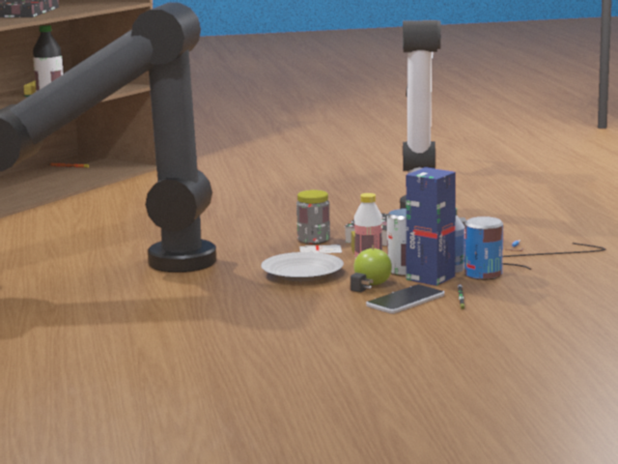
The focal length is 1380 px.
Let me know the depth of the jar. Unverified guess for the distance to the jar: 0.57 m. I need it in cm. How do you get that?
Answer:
Real span ≈ 11.4 cm
Opposite edges: (313, 190), (313, 244)
Apparent span = 244 − 190 = 54 px
Depth = focal length × real span ÷ apparent span = 1380 × 11.4 ÷ 54 = 291.3 cm
